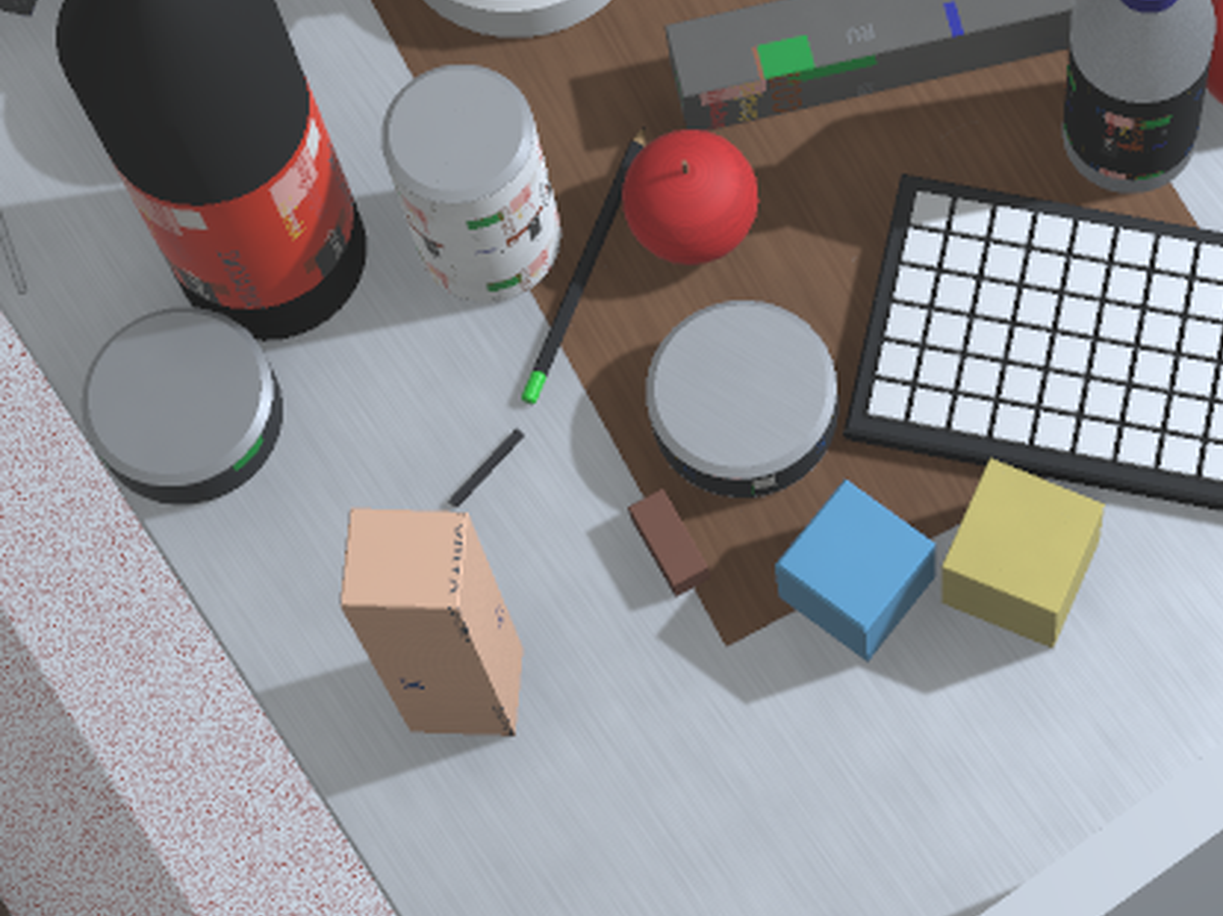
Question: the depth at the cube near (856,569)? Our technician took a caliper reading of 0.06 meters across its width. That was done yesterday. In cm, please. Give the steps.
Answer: True size = 6.0 cm, as given
Endpoints: (804, 531), (908, 609)
Apparent size = sqrt((908 - 804)**2 + (609 - 531)**2) = 130 px
Focal length ~ 3400 px
Distance = focal length * true size / apparent size = 3400 * 6.0 / 130 = 156.9 cm
